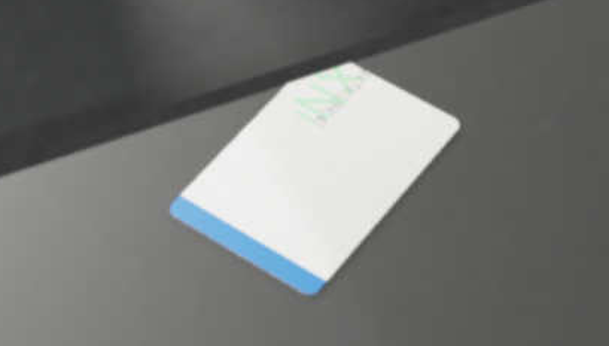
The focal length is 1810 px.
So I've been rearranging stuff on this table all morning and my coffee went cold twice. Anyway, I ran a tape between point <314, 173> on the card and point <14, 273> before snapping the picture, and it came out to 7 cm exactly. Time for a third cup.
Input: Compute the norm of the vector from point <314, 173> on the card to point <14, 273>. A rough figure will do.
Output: 7 cm
